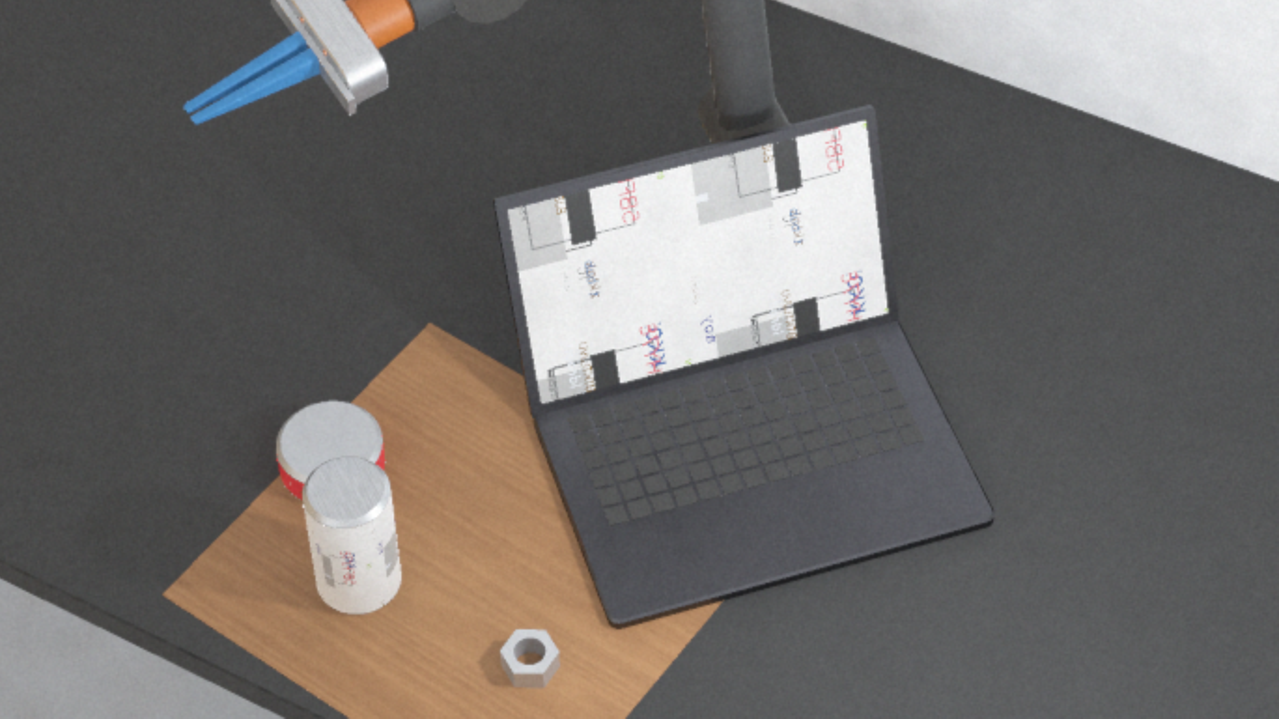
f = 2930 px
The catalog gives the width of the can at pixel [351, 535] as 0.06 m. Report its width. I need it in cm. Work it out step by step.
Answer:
Physical size = 6.0 cm (as stated)
Answer: 6.0 cm
